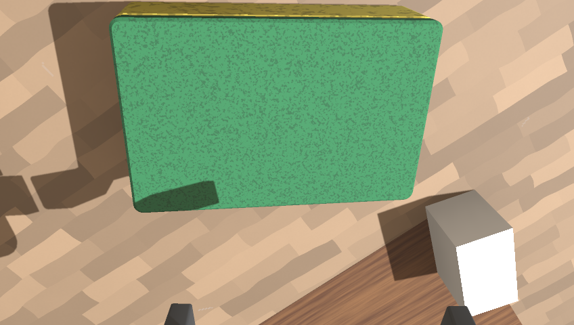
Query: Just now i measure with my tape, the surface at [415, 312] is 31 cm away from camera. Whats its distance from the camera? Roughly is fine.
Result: 31 cm, going by the figure you gave.
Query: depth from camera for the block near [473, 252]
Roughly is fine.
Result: The depth is 24 cm.
